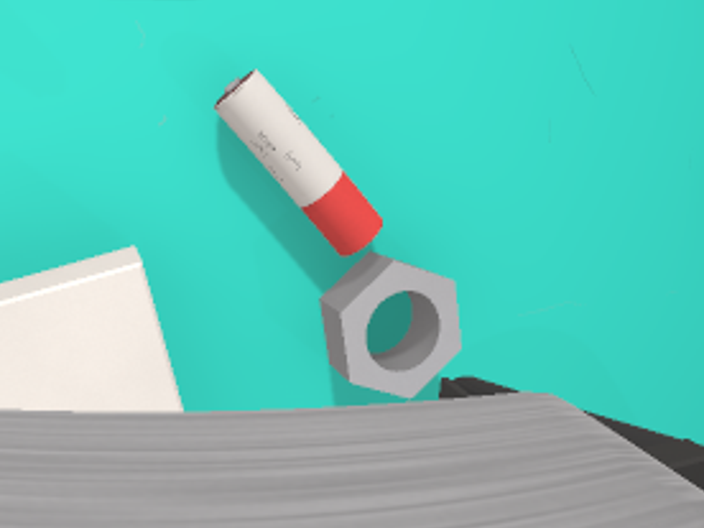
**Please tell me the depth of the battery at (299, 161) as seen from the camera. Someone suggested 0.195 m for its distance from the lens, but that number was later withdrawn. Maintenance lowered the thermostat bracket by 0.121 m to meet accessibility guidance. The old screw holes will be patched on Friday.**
Somewhere near 0.168 m.

